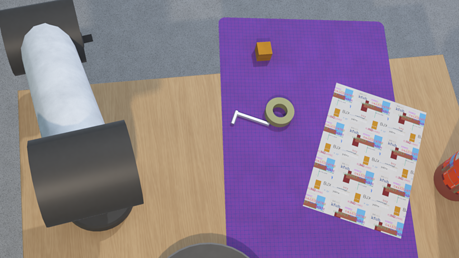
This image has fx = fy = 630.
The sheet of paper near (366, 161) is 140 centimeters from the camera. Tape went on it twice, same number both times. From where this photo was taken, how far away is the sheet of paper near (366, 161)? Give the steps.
Depth = 140.0 cm (as stated)
Answer: 140.0 cm
